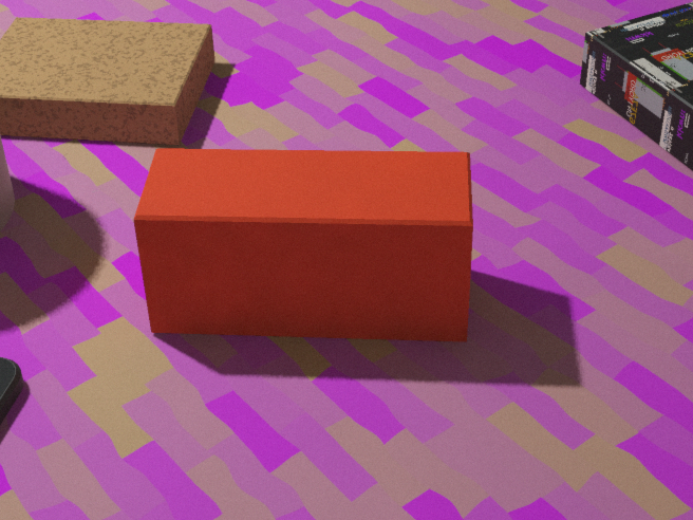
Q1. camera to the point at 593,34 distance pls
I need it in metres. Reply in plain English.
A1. The point at 593,34 is at a depth of 0.562 m.

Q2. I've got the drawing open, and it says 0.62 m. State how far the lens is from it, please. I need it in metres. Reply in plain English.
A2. The z-distance from the camera to the point at 593,34 is 0.62 m.

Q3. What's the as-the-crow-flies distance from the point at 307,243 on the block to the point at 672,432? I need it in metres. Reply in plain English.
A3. The straight-line distance between the point at 307,243 on the block and the point at 672,432 is 0.151 m.

